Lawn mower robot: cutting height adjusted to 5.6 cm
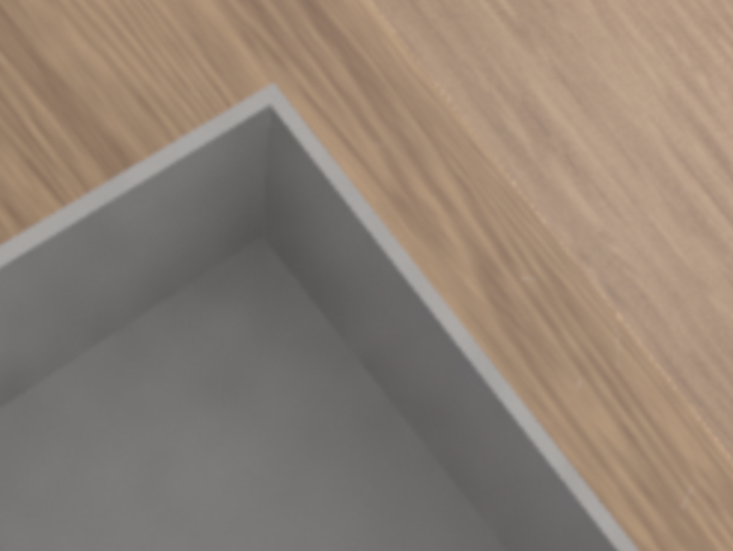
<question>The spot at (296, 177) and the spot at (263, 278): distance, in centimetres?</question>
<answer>6.7 centimetres</answer>
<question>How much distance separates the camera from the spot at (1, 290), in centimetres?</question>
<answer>18.8 centimetres</answer>
